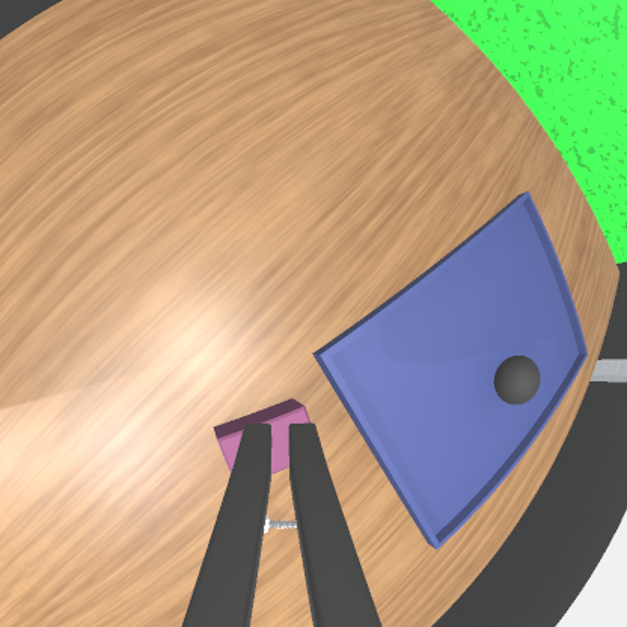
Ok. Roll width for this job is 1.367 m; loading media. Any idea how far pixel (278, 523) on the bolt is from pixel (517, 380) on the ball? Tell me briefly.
It's about 0.195 m.

